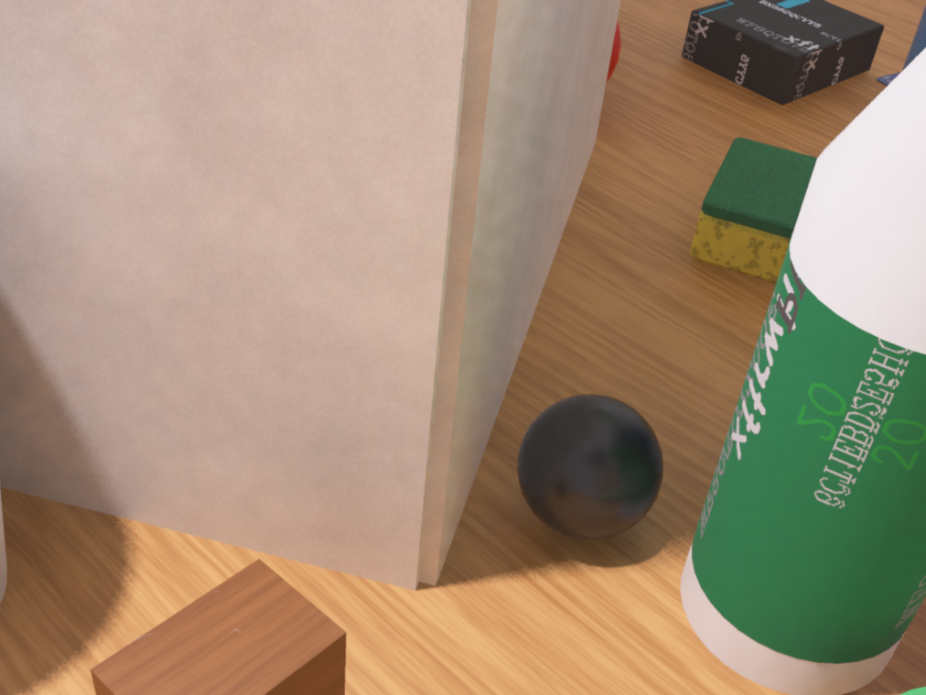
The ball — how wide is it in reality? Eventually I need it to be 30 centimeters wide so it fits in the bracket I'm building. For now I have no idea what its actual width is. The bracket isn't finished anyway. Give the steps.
Depth ≈ 31.3 cm
Edges: (517, 466), (662, 466)
Apparent size = 662 − 517 = 145 px
Focal length ≈ 1100 px
True size = depth × apparent size ÷ focal length = 31.3 × 145 ÷ 1100 = 4.1 cm
